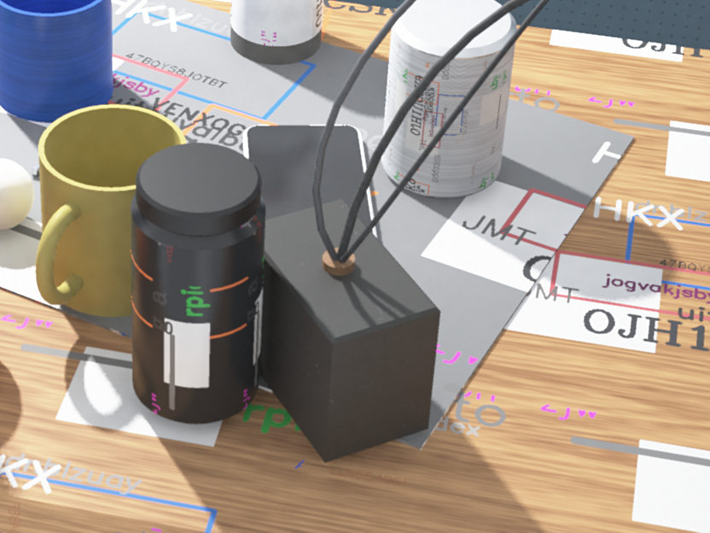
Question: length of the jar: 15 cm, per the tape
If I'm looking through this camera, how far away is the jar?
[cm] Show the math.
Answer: Physical size = 15.0 cm, as given
Opposite edges: (198, 143), (198, 424)
Size in the image = 424 - 143 = 281 px
Focal length ≈ 2070 px
Depth = focal length * physical size / size in the image = 2070 * 15.0 / 281 = 110.5 cm
